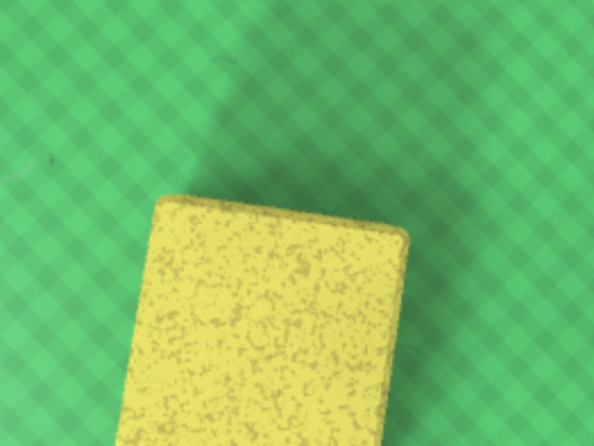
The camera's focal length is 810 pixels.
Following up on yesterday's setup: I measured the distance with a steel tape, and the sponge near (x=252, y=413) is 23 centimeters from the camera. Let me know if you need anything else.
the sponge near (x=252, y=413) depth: 23 centimeters
